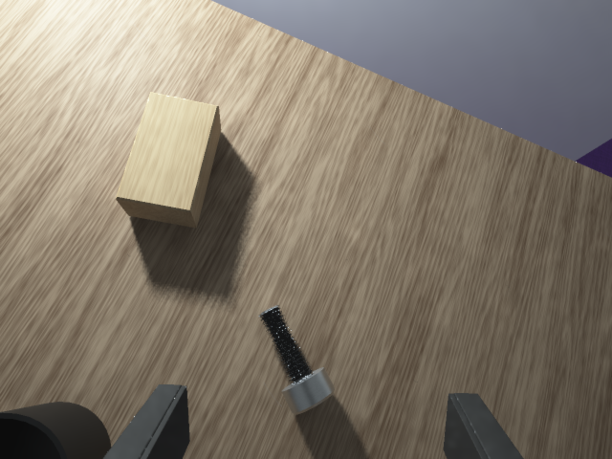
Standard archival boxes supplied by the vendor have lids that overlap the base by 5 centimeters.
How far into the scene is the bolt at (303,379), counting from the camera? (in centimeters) ~31.4 centimeters.
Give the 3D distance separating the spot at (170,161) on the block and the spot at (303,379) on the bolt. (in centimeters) ~20.5 centimeters.
